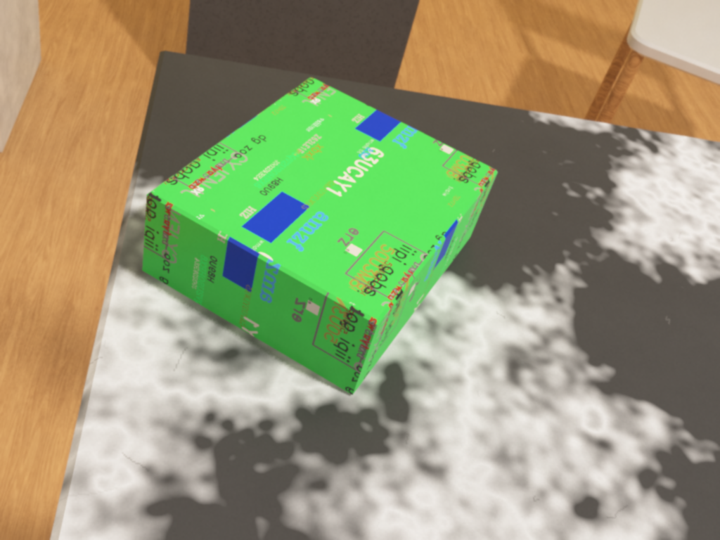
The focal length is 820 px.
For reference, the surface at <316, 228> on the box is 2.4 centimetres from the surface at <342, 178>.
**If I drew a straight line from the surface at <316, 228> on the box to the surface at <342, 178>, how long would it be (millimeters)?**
24

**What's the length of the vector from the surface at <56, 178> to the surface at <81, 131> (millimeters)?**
162

